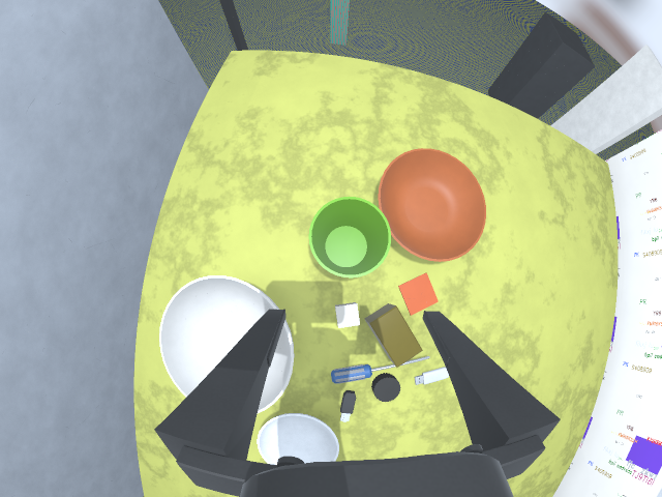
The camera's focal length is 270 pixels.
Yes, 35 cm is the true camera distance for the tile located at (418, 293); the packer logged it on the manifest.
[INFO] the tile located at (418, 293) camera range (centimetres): 35
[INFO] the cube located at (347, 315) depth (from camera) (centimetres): 32
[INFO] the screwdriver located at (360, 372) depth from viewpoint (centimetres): 32
